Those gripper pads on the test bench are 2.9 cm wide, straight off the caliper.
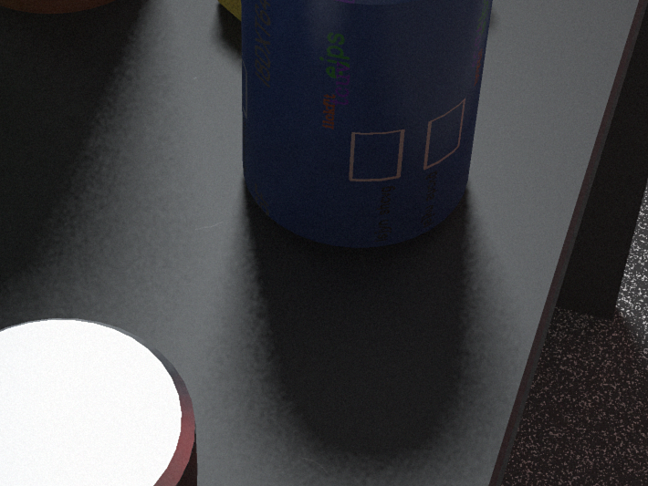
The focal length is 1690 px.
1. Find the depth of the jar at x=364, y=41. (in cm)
51.5 cm.
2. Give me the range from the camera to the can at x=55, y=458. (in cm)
48.8 cm.
